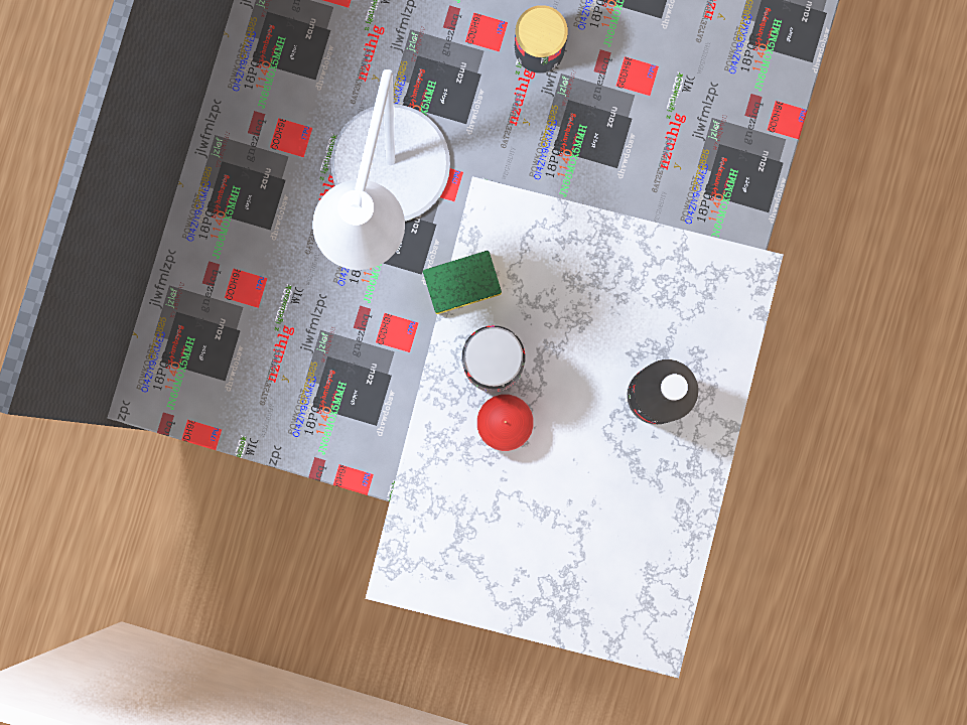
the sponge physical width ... 0.06 m
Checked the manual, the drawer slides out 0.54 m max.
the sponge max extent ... 0.09 m
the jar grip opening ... 0.08 m
